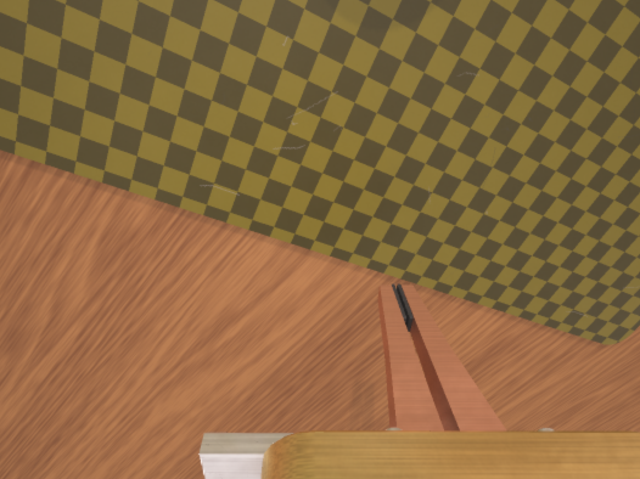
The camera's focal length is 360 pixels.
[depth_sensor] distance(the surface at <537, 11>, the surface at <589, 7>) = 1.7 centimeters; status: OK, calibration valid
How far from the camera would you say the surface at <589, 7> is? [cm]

11.5

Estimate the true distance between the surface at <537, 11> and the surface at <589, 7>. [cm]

1.7

